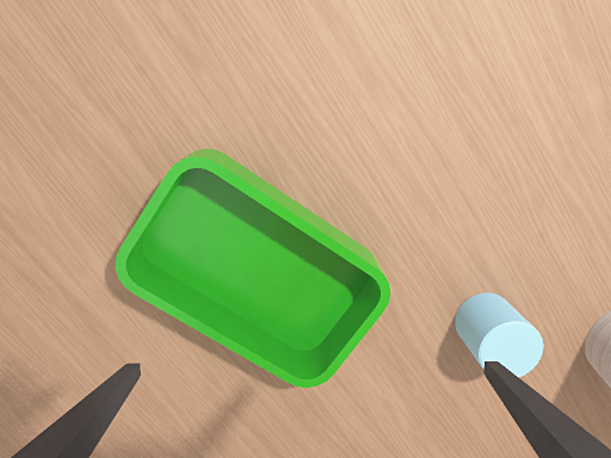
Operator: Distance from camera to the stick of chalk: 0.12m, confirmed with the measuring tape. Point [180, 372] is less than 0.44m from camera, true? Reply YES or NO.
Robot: YES.
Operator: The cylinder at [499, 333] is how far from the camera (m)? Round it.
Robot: Approx. 0.32m.
